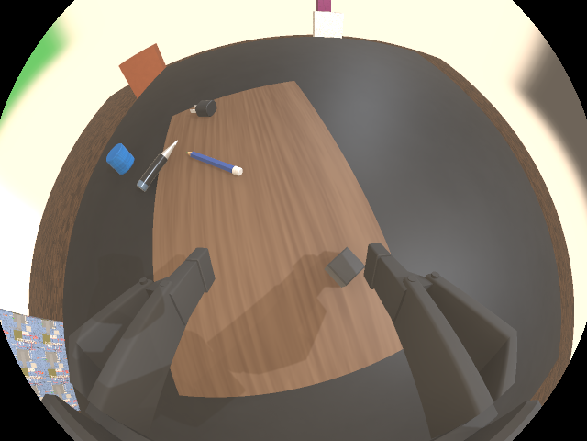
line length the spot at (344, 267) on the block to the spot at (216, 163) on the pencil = 17.4 centimeters.
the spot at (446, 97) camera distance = 29.6 centimeters.
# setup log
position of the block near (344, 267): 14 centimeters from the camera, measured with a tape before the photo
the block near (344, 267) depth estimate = 14 centimeters.
